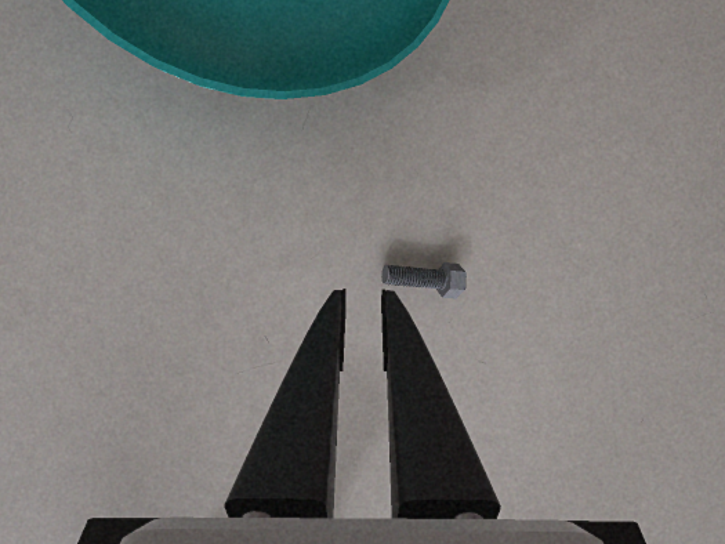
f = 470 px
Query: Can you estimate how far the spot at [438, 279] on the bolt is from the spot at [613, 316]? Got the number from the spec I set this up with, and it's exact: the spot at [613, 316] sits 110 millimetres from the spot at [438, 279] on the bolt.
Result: 110 millimetres.
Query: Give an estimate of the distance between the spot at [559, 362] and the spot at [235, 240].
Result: Approx. 169 millimetres.
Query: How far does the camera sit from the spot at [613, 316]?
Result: Approx. 251 millimetres.
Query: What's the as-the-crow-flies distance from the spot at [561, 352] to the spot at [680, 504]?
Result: Approx. 114 millimetres.
